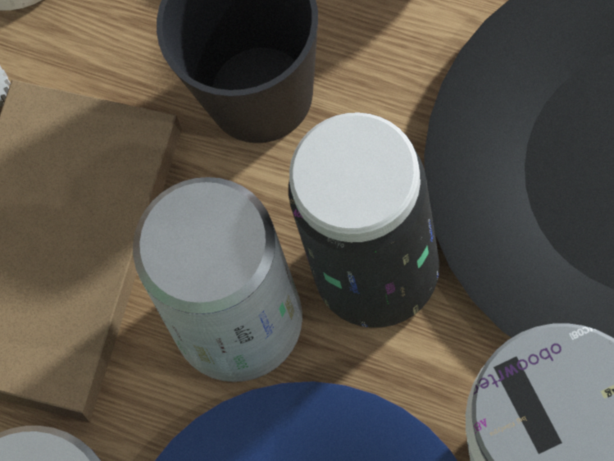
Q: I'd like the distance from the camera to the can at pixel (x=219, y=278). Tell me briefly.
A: Depth: 0.994m.
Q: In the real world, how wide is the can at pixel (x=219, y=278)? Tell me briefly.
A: Maybe 0.064m.
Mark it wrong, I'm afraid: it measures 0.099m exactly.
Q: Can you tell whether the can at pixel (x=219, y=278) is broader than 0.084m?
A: yes
